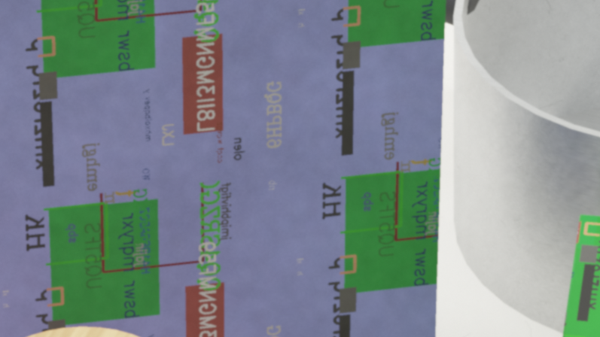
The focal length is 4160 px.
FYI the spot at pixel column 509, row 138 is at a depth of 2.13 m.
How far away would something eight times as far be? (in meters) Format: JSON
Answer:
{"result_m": 17.04}
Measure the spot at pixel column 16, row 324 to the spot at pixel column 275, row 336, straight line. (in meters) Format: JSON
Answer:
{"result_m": 0.13}
